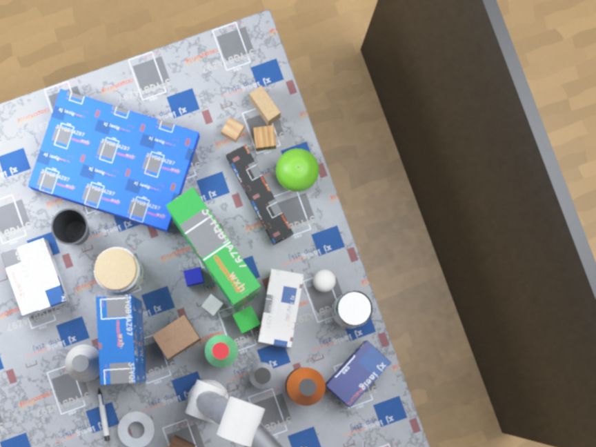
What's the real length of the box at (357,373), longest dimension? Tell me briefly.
0.11 m.

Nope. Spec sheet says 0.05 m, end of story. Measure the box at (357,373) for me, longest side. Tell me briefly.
The stated value is 0.05 m.

